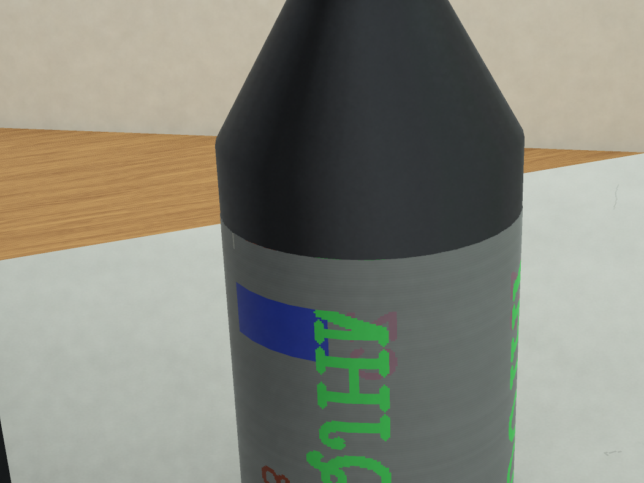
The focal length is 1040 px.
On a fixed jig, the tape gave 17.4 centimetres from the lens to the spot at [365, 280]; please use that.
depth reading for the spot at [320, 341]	18 centimetres.
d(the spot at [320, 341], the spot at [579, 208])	26.8 centimetres.
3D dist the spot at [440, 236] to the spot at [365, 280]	1.4 centimetres.
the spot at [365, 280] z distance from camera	17.4 centimetres.
